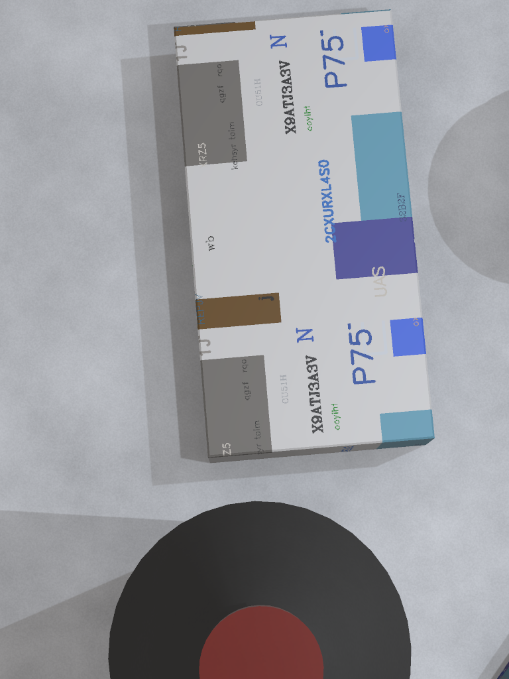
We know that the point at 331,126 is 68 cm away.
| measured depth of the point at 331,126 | 68 cm |
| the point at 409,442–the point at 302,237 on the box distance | 9.9 cm |
